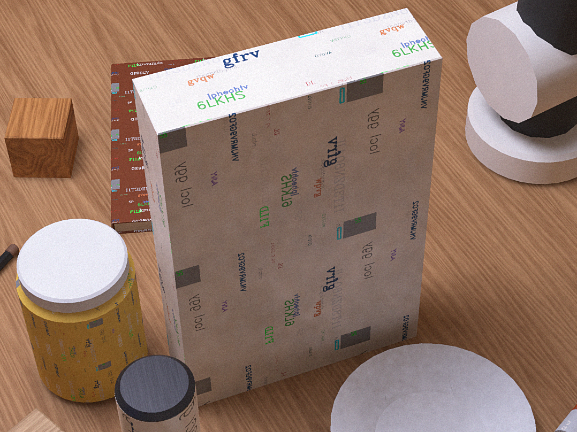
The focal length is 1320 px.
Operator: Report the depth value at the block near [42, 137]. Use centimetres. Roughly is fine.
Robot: approx. 114 centimetres
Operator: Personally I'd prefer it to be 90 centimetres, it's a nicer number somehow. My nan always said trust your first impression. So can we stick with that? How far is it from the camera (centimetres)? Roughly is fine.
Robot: approx. 114 centimetres
